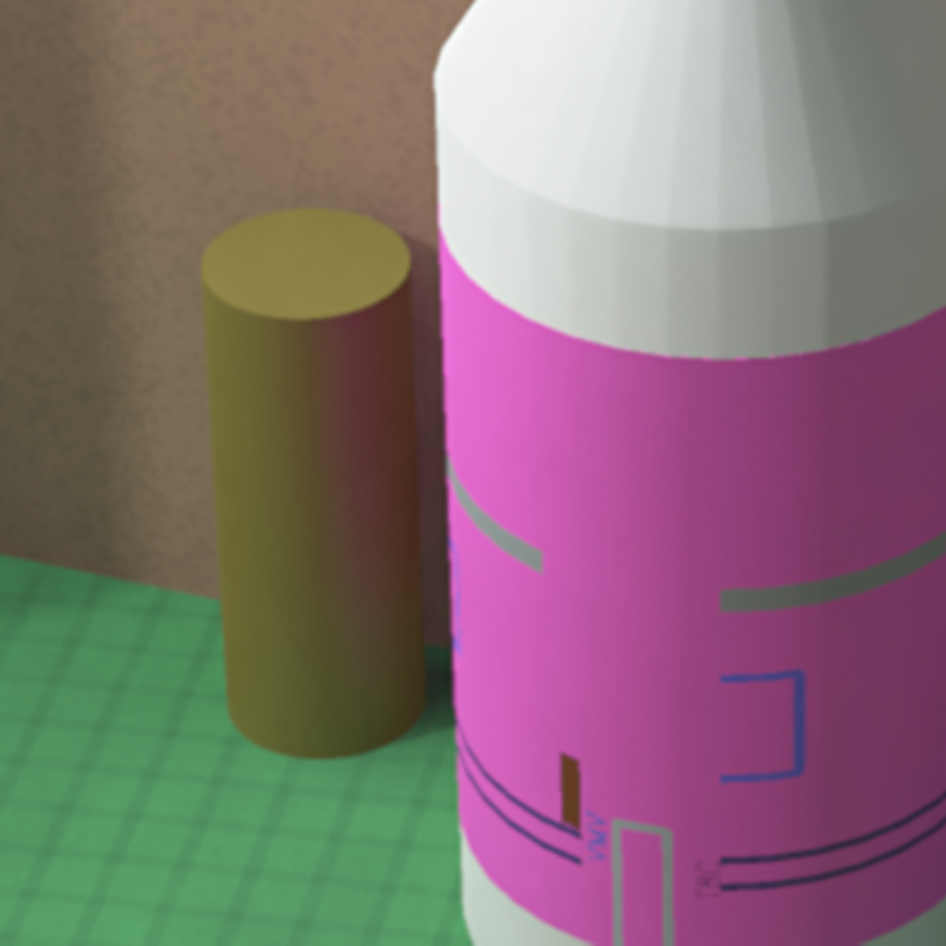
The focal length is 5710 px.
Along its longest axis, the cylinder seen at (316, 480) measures 75 millimetres.
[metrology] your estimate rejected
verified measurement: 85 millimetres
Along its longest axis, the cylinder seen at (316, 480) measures 85 millimetres.
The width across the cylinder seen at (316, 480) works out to 30 millimetres.
